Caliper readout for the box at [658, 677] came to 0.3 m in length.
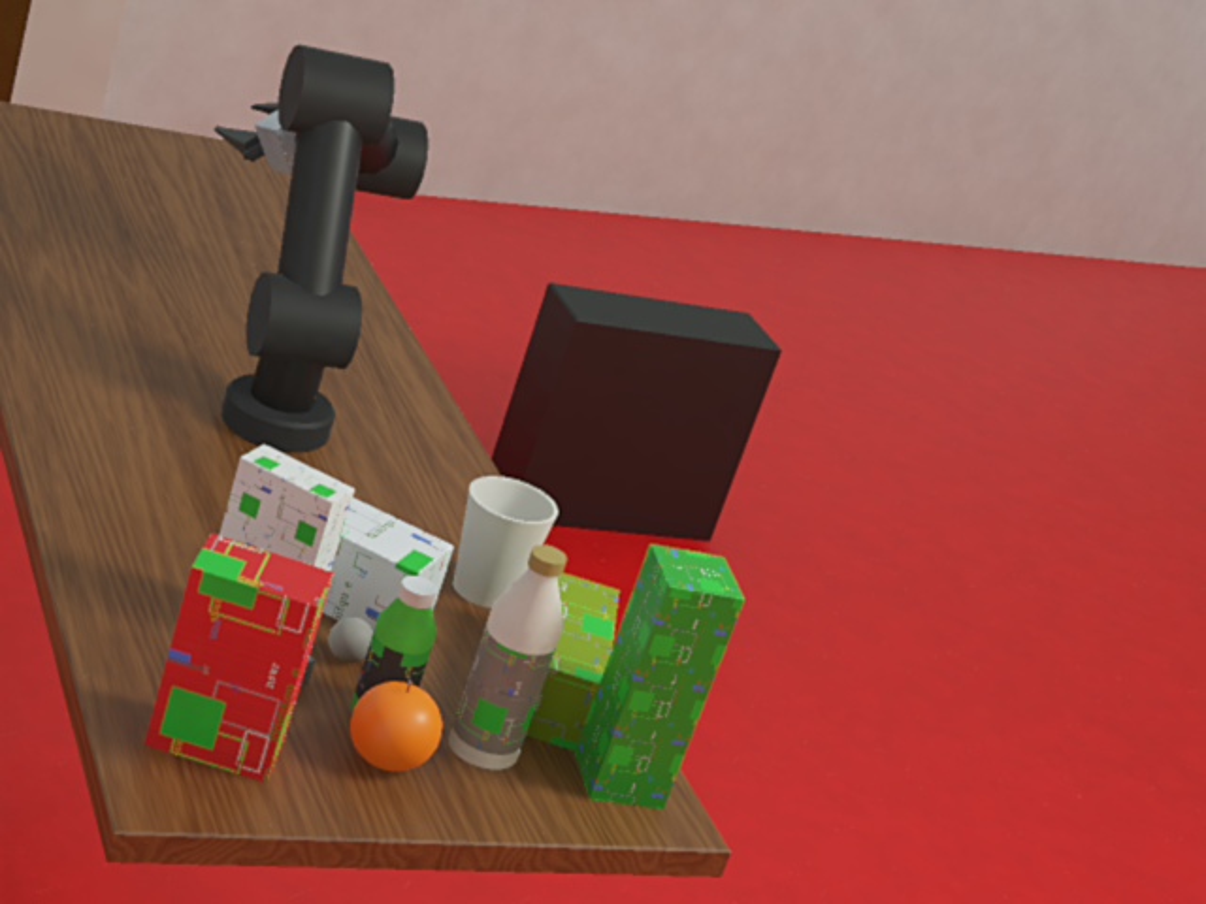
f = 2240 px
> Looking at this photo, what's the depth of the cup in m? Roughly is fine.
2.8
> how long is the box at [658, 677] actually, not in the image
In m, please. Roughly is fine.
0.3
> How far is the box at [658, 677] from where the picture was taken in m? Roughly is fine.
2.5
